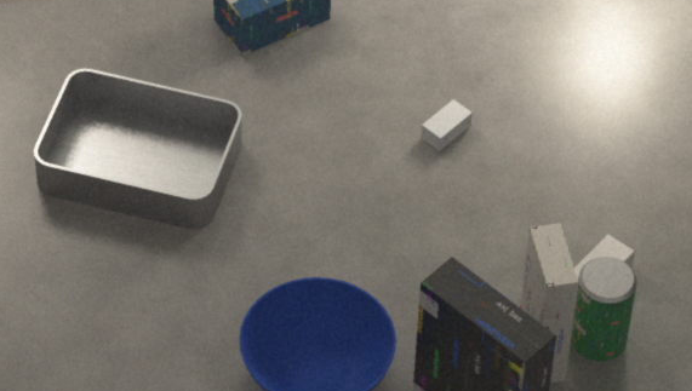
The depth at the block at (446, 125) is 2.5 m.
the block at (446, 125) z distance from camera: 2.5 m
